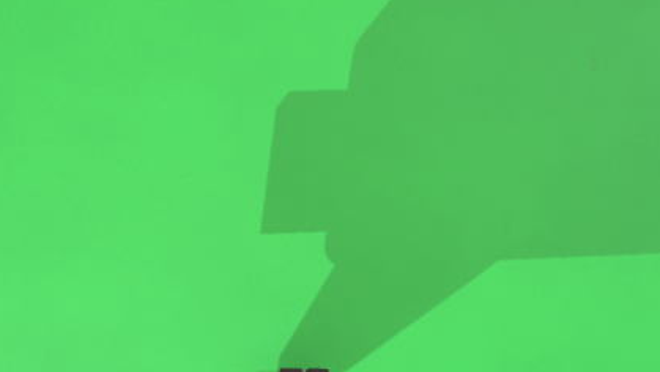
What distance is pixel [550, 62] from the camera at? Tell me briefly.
Along the camera's viewing axis, pixel [550, 62] is 13.8 centimeters out.
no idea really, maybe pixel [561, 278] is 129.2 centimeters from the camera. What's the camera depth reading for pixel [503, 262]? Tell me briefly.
The z-distance from the camera to pixel [503, 262] is 14 centimeters.
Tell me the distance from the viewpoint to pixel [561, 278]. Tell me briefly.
Relative to the camera, pixel [561, 278] sits at a depth of 14.3 centimeters.
